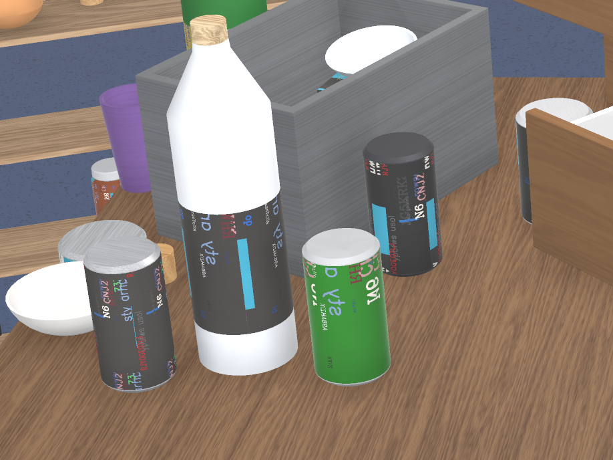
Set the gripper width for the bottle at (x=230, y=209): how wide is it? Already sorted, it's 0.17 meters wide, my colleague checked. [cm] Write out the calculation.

True size ≈ 17.0 cm (given)
So the width is 17.0 cm.
